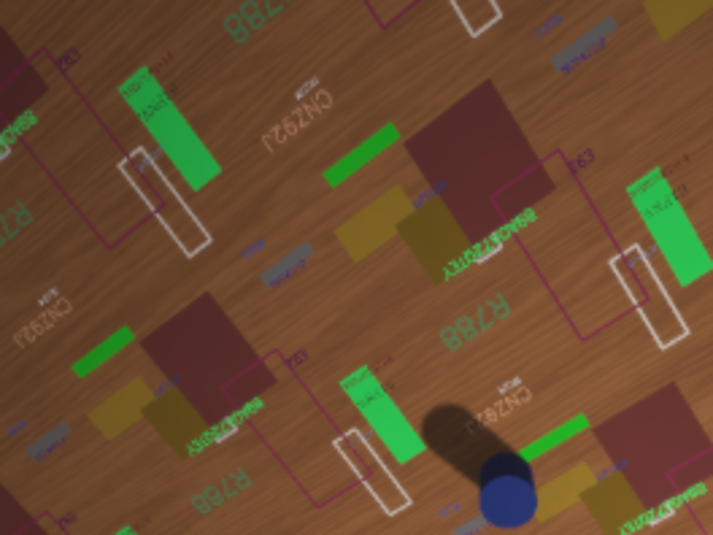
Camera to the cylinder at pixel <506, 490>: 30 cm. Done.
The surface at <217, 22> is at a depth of 33.9 cm.
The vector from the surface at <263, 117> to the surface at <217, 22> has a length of 4.4 cm.
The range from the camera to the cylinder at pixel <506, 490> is 30 cm.
